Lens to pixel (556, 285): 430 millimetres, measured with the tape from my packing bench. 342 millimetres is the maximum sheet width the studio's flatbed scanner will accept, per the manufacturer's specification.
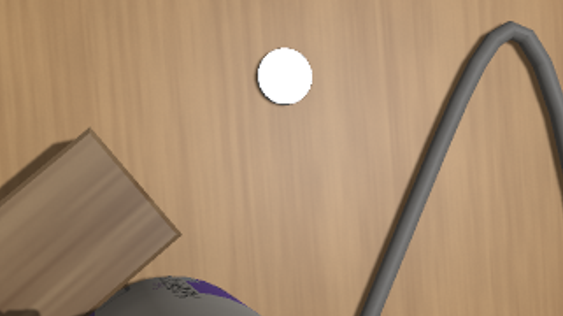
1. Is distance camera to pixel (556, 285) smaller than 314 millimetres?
No.
